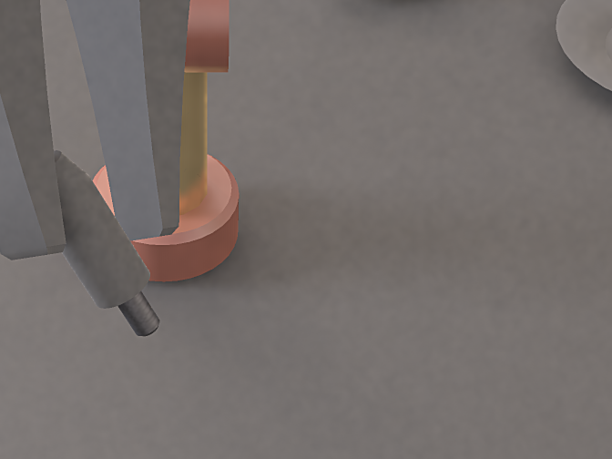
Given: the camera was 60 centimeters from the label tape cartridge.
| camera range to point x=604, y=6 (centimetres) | 98.1 |
